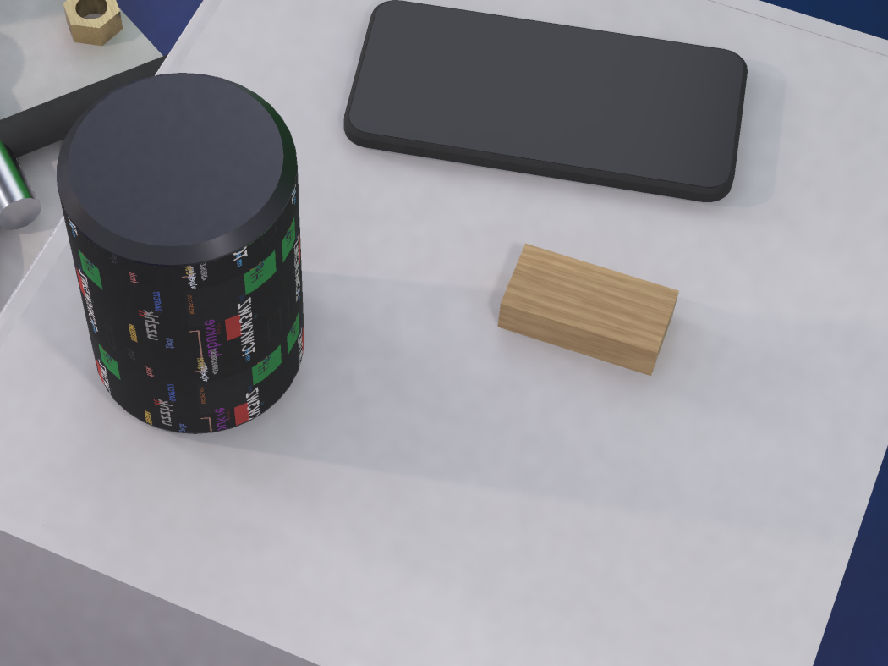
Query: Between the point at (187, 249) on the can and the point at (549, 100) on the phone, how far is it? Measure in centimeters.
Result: About 21.1 cm
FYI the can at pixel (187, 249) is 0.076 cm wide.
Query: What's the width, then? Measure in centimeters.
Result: Roughly 7.2 cm. The 0.076 cm figure must have the wrong number or unit.
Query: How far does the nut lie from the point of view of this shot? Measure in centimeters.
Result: About 118 cm
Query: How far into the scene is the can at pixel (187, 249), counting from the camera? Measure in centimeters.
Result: About 56.2 cm
